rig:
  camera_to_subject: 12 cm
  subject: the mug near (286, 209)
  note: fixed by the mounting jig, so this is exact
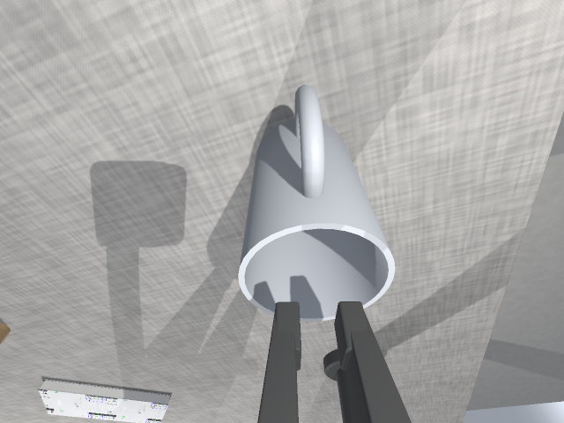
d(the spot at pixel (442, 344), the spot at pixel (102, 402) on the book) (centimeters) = 62.8
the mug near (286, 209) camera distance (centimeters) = 12
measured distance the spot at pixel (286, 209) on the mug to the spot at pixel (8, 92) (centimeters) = 21.5
